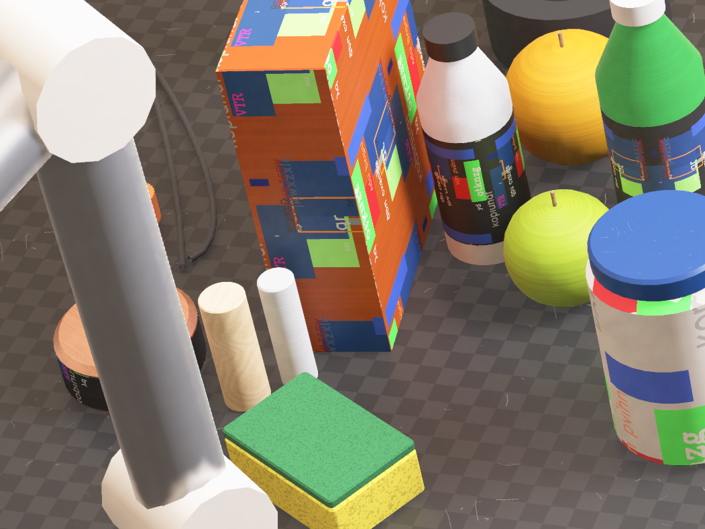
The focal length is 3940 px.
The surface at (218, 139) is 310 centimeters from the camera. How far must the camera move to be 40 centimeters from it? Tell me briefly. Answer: That would be 270 centimeters.
